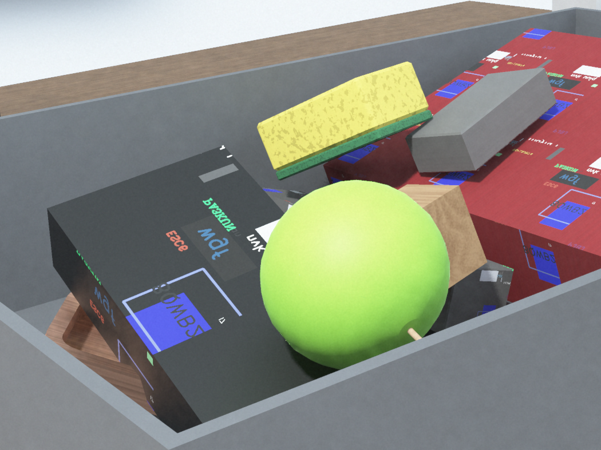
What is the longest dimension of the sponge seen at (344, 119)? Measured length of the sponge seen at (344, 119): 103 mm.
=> 103 mm.
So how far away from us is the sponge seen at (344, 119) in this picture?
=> It's 671 mm away.
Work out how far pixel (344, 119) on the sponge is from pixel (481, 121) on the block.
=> Straight line: 80 mm.
